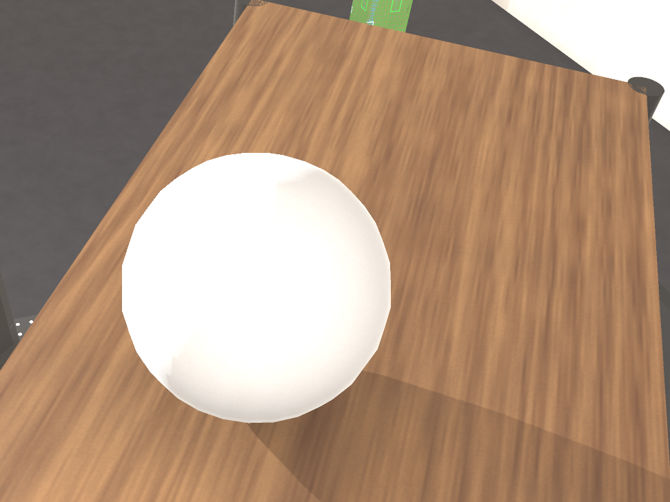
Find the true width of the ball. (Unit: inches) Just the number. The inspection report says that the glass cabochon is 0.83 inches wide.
2.5
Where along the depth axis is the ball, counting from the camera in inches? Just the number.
7.3
